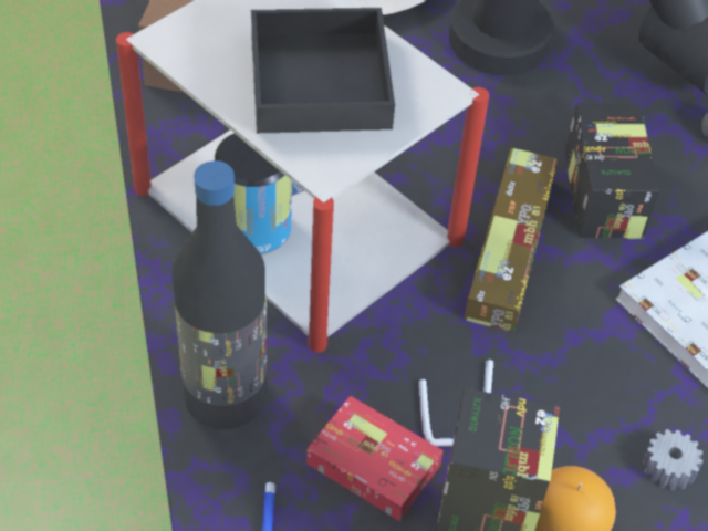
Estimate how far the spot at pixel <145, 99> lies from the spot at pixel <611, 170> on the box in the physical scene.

50.8 centimeters.

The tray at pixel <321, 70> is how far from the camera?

122.8 centimeters.

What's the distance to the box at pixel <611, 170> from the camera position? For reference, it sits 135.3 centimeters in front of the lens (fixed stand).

135.3 centimeters.

